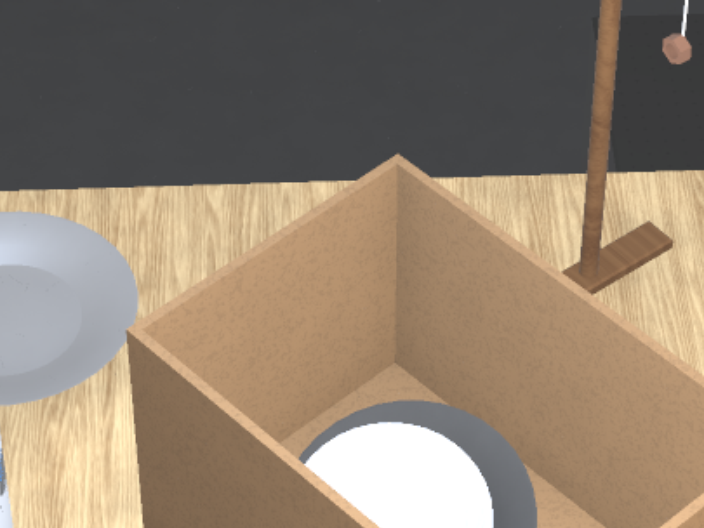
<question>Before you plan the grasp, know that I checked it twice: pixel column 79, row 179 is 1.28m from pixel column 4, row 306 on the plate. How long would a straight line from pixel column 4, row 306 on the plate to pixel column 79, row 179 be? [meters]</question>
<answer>1.28m</answer>
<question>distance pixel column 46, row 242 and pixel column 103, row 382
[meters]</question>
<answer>Around 0.14m</answer>
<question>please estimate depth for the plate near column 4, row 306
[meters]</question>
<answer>Around 1.97m</answer>
